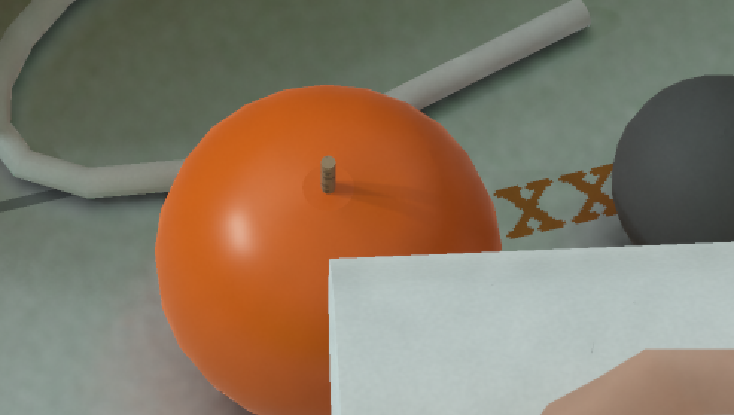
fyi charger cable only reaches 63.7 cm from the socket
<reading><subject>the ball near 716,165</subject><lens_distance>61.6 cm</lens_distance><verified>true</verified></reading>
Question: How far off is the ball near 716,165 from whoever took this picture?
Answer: 61.6 cm

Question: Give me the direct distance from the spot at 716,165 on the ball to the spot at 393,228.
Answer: around 6.5 cm

